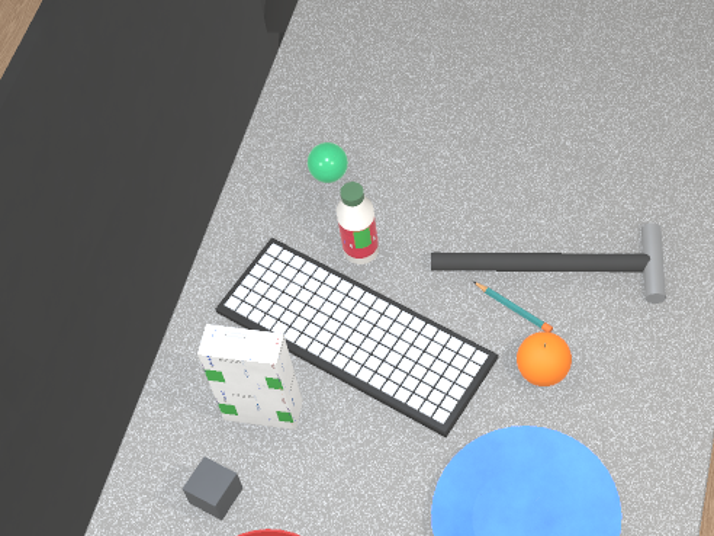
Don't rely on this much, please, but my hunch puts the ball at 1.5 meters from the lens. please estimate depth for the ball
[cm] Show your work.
Actual span ≈ 5.4 cm
Edges: (308, 162), (347, 162)
Apparent span = 347 − 308 = 39 px
Focal length ≈ 1360 px
Depth = focal length × actual span / apparent span = 1360 × 5.4 / 39 = 188.3 cm
